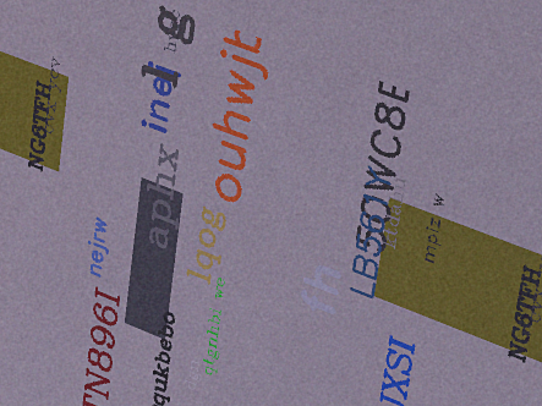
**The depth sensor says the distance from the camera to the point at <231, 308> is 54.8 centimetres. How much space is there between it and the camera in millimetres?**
548 mm

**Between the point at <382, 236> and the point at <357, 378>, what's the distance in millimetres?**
around 30 mm

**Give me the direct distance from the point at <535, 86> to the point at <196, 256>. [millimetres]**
around 86 mm

